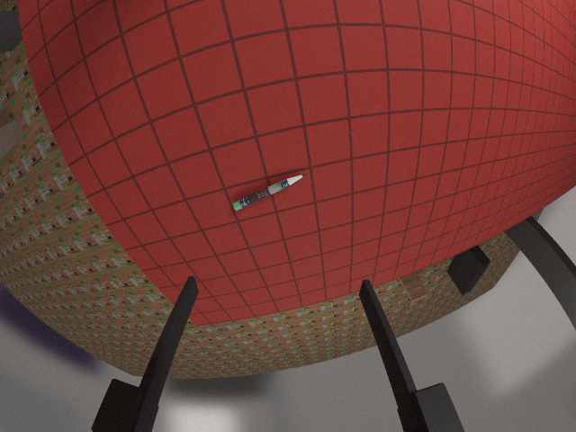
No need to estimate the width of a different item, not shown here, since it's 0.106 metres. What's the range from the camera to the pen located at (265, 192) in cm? 27.9
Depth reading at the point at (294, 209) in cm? 31.5
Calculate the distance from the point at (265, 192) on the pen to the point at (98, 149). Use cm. 22.4
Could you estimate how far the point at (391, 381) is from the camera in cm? 7.6
